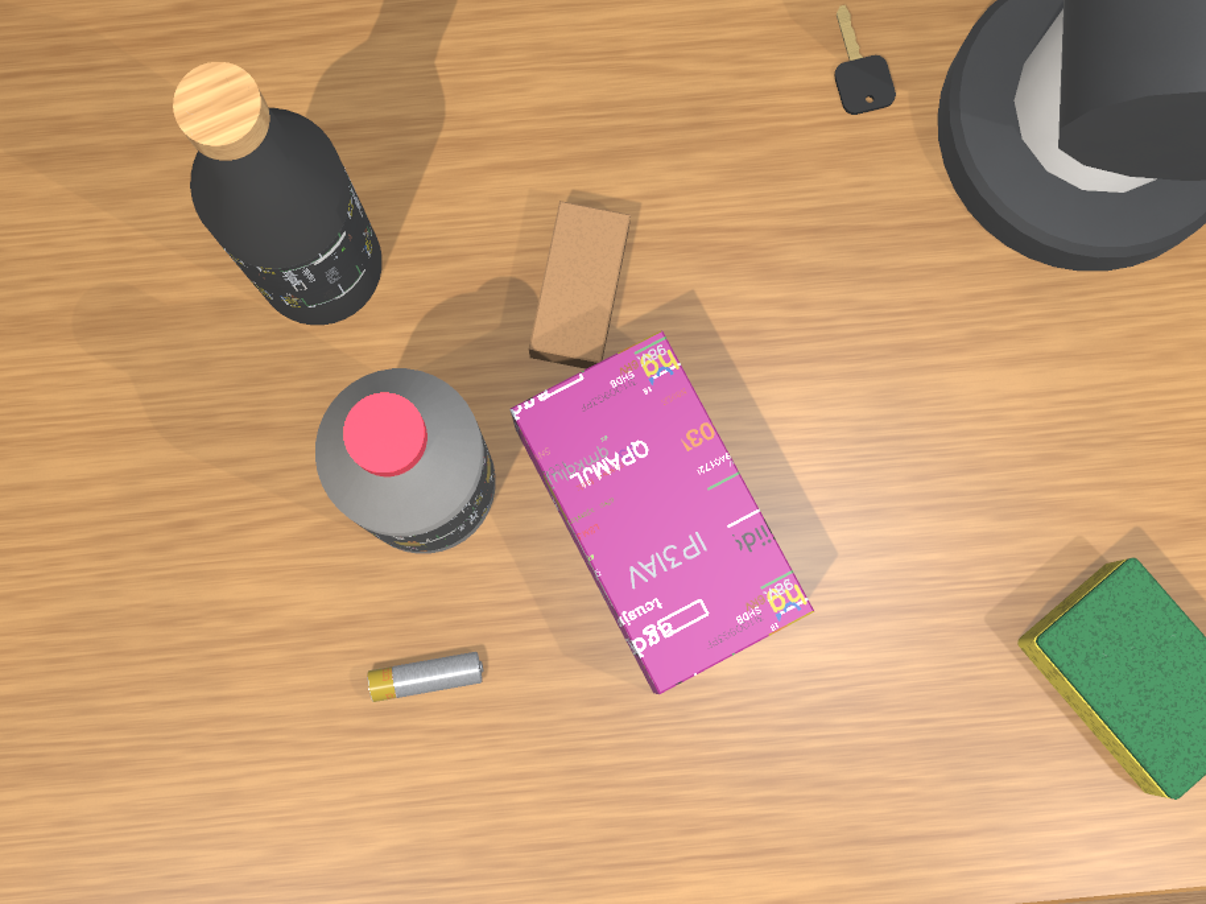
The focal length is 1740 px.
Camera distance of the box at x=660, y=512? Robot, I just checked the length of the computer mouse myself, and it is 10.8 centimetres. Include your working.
True span ≈ 13.5 cm
Edges: (584, 371), (734, 653)
Span in pixels = √((734 − 584)² + (653 − 371)²) = 319 px
Depth = focal length × true span ÷ span in pixels = 1740 × 13.5 ÷ 319 = 73.6 cm
